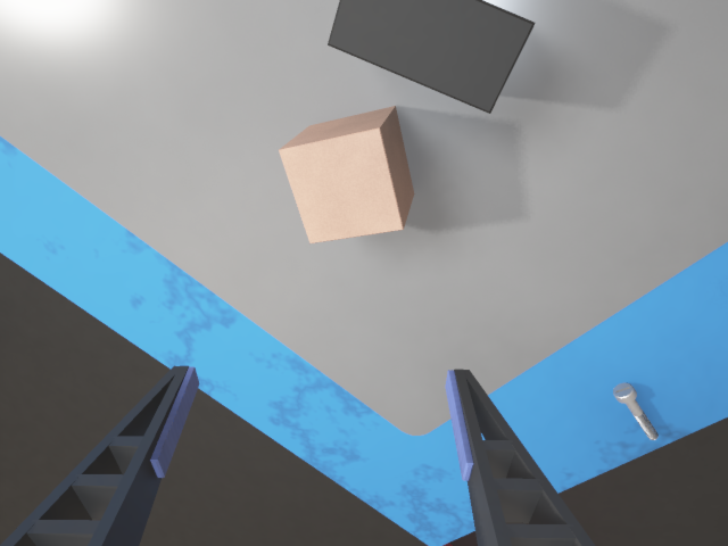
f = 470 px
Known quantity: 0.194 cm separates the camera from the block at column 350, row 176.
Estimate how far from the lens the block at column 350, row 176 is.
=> About 0.194 m, going by the photo. Is 0.194 cm a typo?
